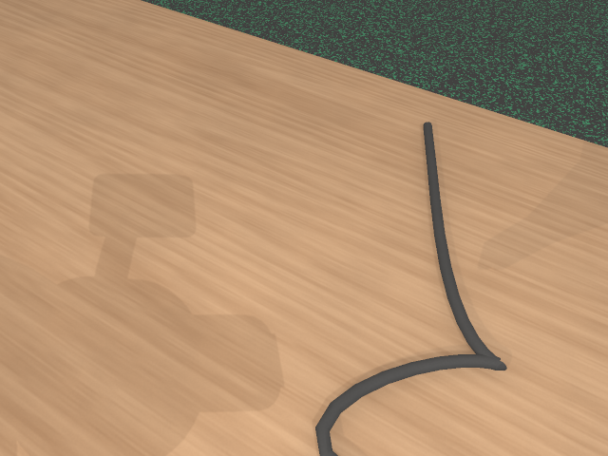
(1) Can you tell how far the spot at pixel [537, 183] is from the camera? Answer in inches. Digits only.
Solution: 13.6
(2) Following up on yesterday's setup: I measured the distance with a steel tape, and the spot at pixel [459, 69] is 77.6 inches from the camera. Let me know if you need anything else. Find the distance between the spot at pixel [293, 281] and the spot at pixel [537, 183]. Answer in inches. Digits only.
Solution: 6.5
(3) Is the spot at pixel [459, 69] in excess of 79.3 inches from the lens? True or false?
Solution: false
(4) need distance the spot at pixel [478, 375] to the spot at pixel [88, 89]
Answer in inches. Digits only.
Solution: 12.8
